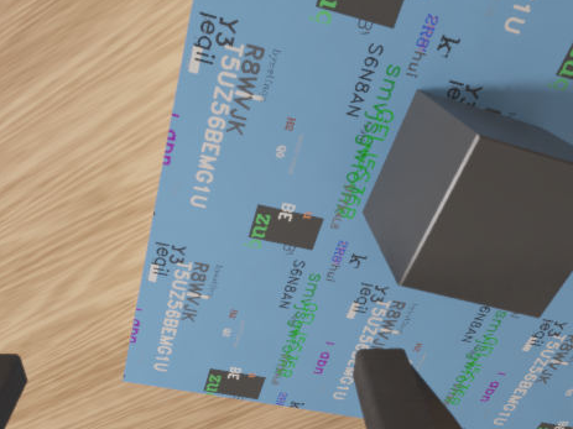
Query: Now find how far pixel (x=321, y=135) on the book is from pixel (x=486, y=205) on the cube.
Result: Close to 4.8 cm.
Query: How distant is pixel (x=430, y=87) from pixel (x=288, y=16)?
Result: About 4.2 cm, straight-line.
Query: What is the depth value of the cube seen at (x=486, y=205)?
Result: Roughly 10.8 cm.
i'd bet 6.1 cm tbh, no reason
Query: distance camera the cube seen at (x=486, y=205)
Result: 10.8 cm, roughly.
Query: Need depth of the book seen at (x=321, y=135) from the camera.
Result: The book seen at (x=321, y=135) sits about 13.8 cm away.
